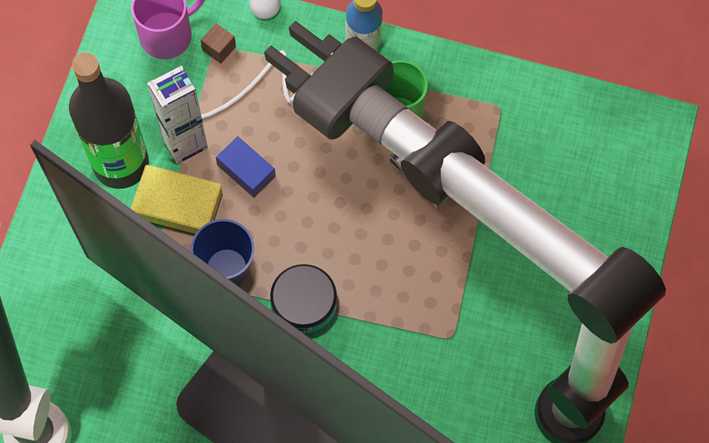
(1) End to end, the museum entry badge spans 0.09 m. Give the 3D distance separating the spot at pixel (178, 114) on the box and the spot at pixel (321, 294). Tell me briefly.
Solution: They're about 0.29 m apart.
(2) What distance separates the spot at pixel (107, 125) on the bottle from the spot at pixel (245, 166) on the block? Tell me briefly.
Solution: 0.23 m
